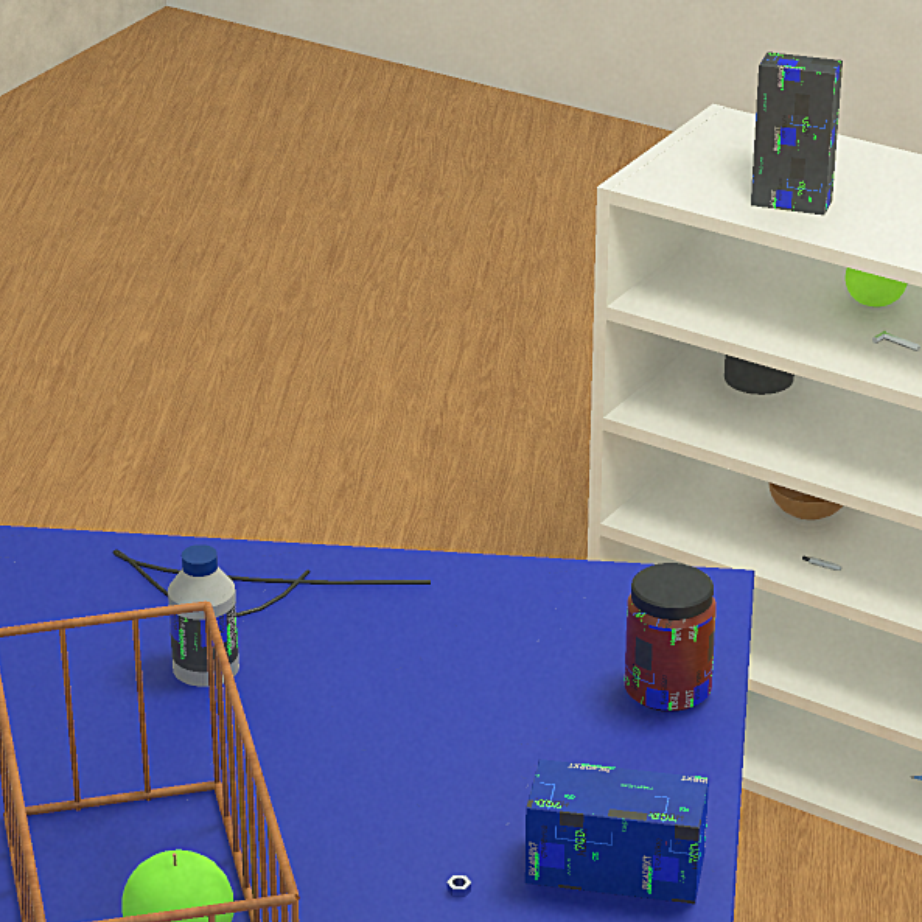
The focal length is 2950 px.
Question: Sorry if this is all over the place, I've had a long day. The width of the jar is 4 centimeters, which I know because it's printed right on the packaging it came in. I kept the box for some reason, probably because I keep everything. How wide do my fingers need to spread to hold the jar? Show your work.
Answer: True size = 4.0 cm, as given
There's nothing to calculate: the width is 4.0 cm.
